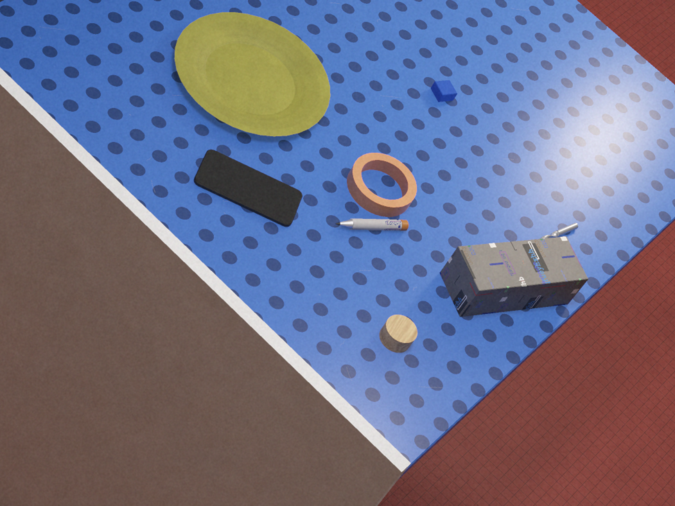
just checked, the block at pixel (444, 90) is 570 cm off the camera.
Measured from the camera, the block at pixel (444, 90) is 570 cm away.
